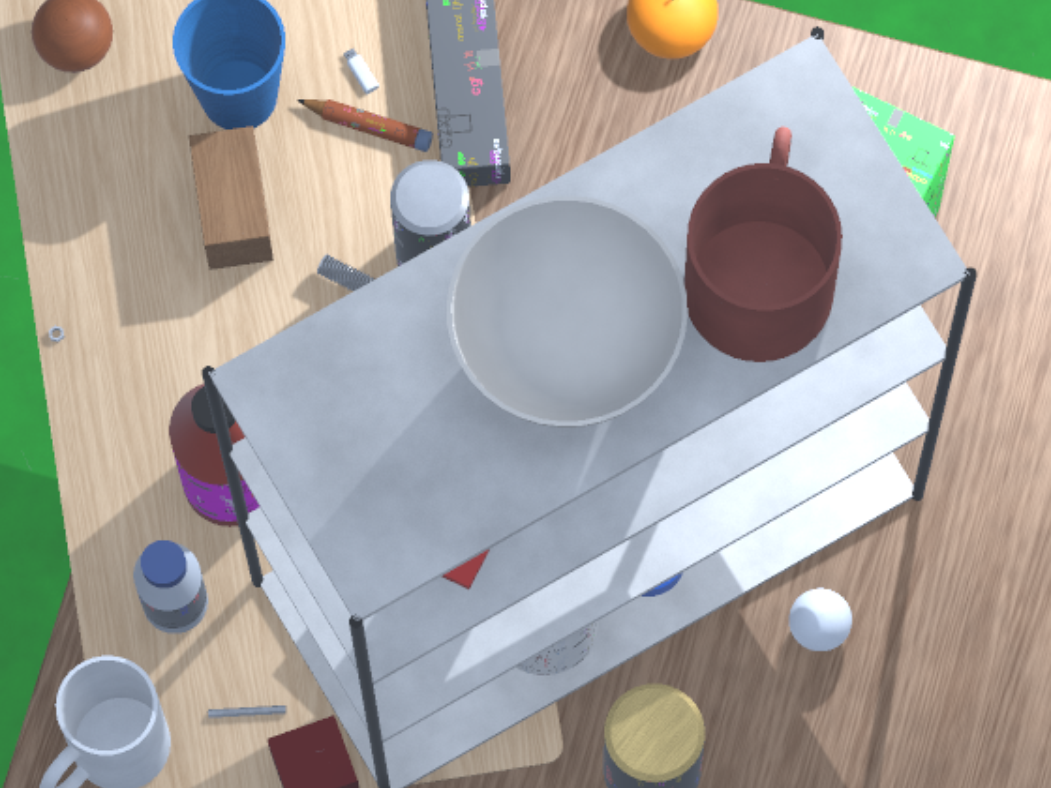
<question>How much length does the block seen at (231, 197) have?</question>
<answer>0.09 m</answer>
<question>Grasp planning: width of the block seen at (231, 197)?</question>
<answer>0.04 m</answer>
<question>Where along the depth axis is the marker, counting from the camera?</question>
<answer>3.7 m</answer>
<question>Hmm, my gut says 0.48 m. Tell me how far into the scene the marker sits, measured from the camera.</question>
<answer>3.7 m</answer>
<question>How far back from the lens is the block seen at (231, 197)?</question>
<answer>3.64 m</answer>
